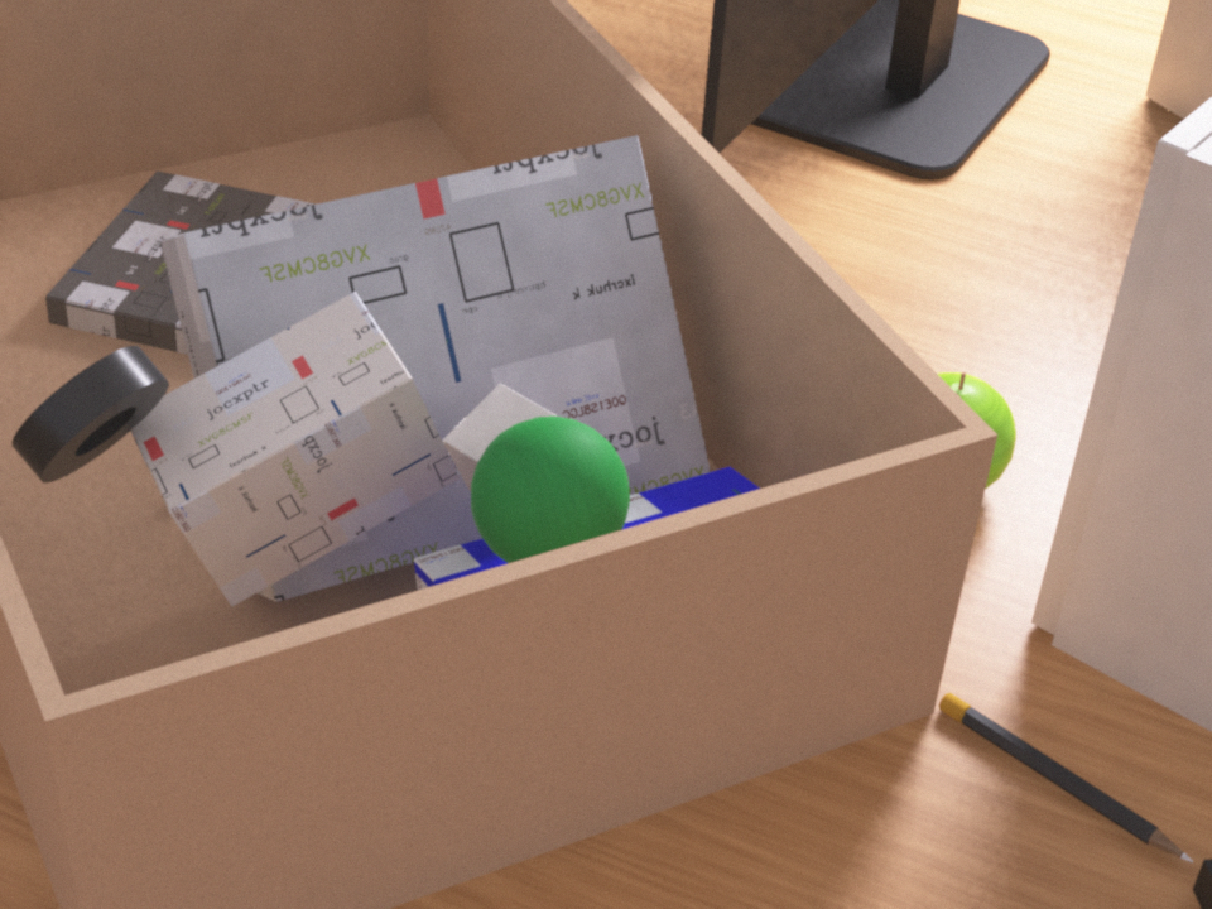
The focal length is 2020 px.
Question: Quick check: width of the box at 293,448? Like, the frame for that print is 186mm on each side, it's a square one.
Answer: 115mm

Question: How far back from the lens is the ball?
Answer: 813mm

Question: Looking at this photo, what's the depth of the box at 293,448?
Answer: 855mm

